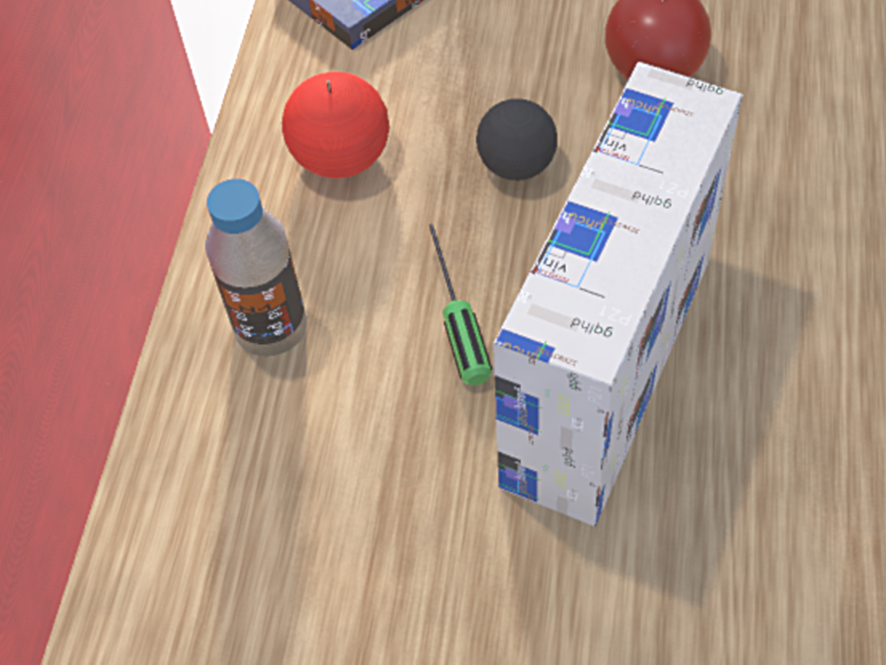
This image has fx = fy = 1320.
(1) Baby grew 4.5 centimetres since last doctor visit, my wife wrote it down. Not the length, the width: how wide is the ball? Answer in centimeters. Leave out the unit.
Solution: 5.4
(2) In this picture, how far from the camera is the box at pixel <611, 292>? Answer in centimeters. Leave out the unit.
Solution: 67.5
